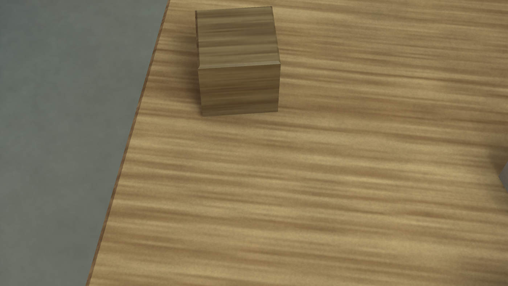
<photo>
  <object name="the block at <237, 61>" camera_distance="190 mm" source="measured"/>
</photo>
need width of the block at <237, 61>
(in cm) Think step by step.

Distance from the camera ≈ 19.0 cm (from the question)
Opposite edges: (197, 63), (280, 58)
Size in the image = sqrt((280 - 197)^2 + (63 - 58)^2) = 83 px
Focal length ≈ 620 px
Physical size = distance from the camera * size in the image / focal length = 19.0 * 83 / 620 = 2.5 cm
